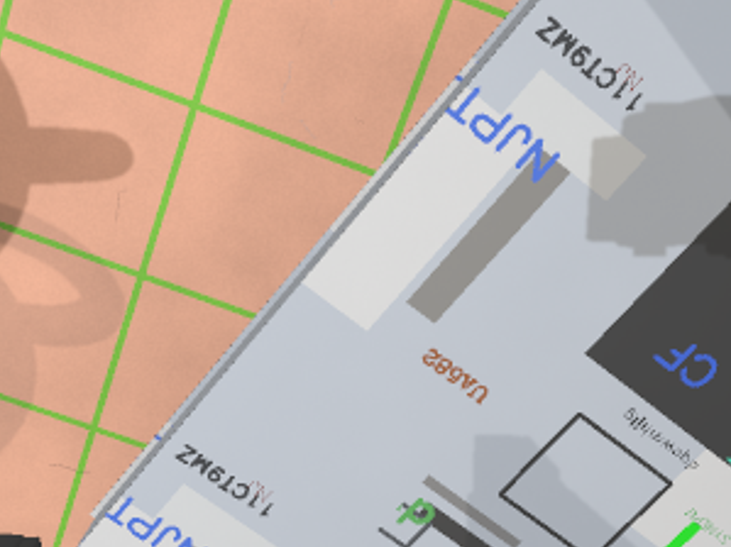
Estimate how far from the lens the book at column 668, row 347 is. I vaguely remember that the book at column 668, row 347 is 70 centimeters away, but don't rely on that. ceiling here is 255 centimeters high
Approximately 21 centimeters
